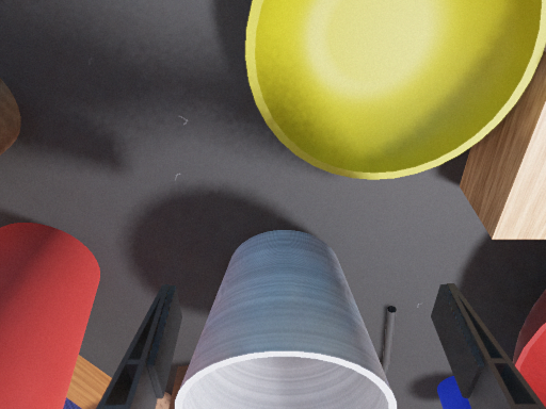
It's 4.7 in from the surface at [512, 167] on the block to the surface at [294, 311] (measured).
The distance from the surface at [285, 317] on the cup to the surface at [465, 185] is 5.1 in.
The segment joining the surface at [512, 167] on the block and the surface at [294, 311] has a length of 4.7 in.
